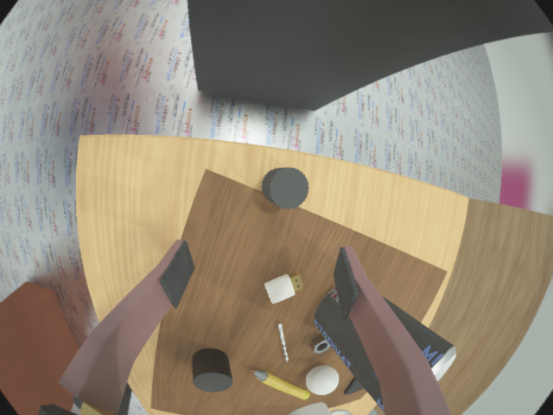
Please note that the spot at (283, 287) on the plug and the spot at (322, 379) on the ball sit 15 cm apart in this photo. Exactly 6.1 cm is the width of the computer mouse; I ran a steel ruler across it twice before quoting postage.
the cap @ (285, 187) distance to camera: 13.5 cm
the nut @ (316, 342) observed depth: 19.2 cm
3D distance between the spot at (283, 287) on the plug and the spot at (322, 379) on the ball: 15 cm
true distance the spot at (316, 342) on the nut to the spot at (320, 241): 12.2 cm
